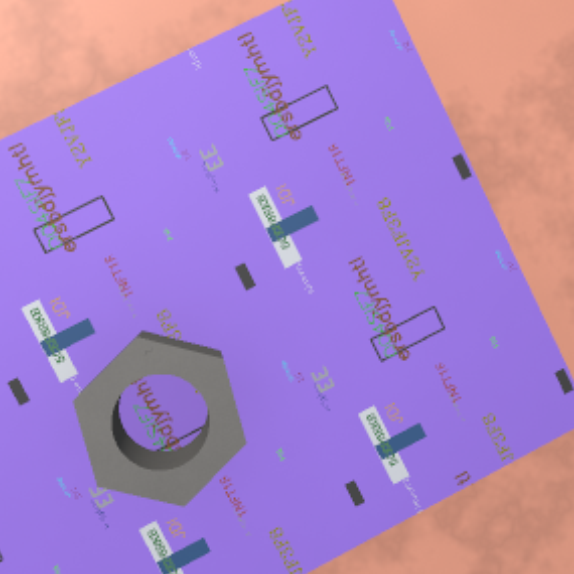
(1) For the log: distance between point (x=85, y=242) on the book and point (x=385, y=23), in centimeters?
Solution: 10.3 cm
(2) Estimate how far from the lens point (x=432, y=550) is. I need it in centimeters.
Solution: 23.5 cm
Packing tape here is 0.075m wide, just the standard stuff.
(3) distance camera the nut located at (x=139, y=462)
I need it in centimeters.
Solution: 19.8 cm
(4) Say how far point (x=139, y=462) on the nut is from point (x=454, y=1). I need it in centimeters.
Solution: 15.8 cm
